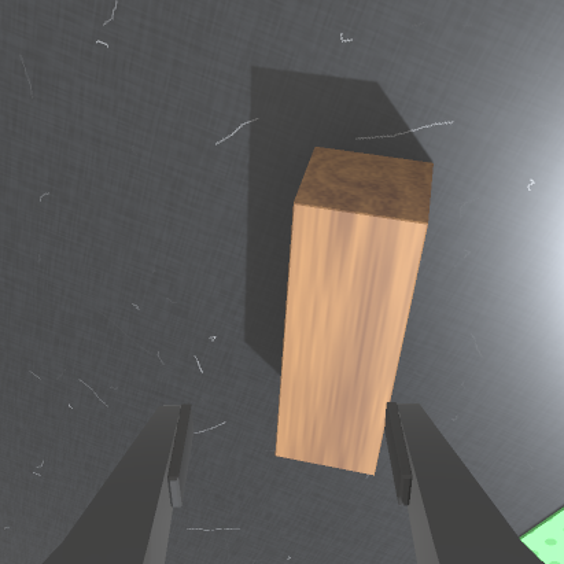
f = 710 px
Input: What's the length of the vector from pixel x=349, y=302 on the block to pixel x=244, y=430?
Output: 0.123m.
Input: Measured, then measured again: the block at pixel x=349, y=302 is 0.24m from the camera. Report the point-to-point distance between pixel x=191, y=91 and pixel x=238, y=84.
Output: 0.017m.
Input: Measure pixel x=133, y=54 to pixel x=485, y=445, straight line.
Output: 0.222m.
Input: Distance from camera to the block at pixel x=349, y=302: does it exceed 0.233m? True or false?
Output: True.
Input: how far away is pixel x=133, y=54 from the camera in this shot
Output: 0.248m.
